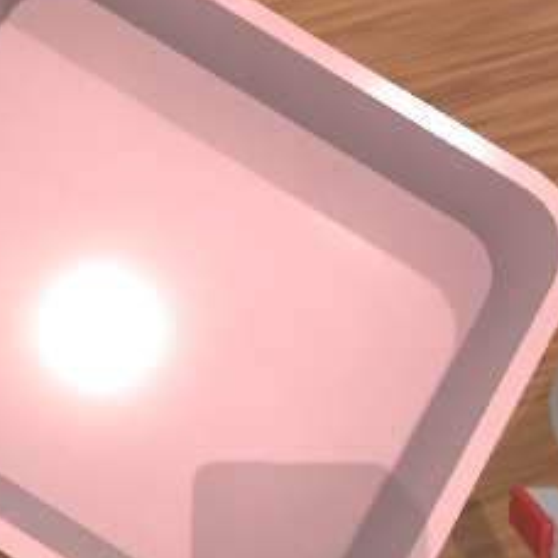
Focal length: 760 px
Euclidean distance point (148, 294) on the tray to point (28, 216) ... 43mm
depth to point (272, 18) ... 197mm
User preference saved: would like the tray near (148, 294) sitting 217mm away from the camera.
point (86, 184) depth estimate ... 225mm
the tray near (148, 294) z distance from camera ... 223mm
